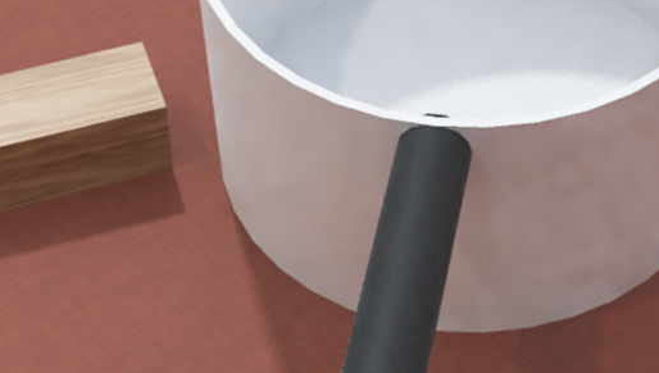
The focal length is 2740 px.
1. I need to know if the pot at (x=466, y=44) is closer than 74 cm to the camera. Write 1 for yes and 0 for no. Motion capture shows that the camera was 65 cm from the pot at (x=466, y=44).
1
